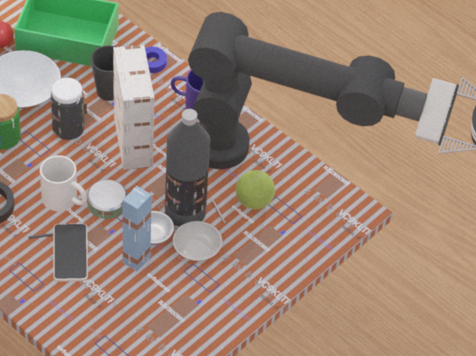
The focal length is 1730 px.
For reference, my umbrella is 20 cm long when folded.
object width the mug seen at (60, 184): 8 cm.
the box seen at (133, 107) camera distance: 359 cm.
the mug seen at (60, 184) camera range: 360 cm.
